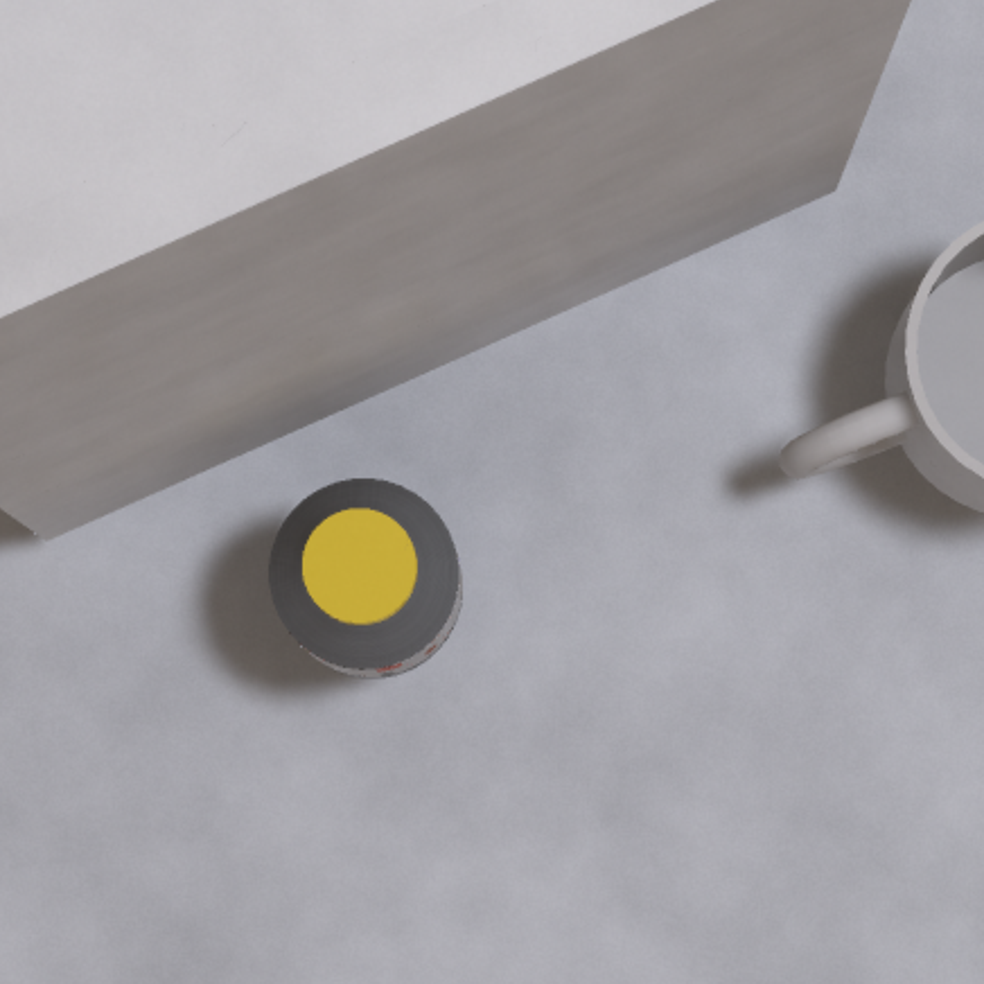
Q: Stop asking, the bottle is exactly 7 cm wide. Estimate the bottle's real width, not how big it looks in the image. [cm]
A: 7
